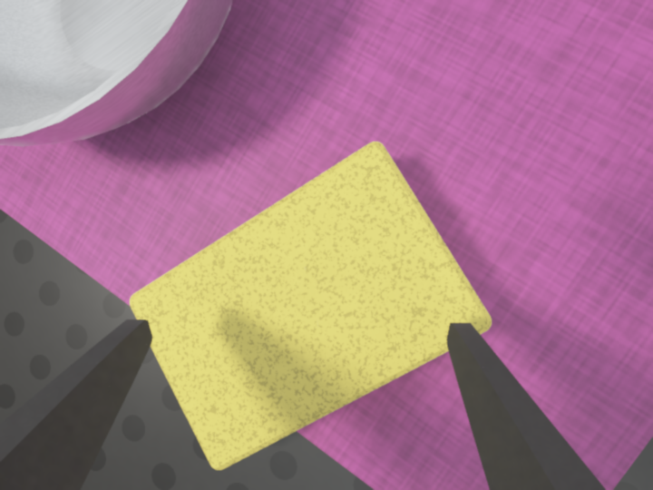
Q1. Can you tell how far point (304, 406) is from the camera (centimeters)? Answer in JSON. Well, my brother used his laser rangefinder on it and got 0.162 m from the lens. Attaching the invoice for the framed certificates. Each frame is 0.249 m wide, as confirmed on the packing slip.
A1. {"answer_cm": 16.2}

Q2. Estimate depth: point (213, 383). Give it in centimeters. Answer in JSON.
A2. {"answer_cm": 17}

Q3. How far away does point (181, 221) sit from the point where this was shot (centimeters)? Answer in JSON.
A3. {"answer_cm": 21.4}

